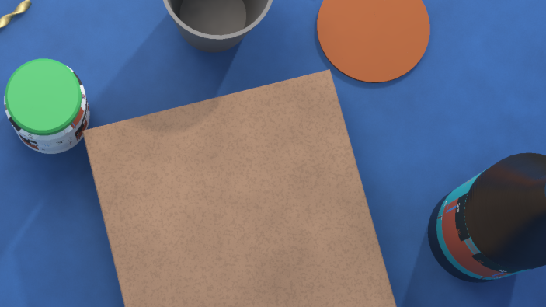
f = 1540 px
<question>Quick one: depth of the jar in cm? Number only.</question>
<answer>113.6</answer>
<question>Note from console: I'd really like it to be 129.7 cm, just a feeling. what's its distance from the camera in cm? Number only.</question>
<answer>113.6</answer>
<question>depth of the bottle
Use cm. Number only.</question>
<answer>99.4</answer>
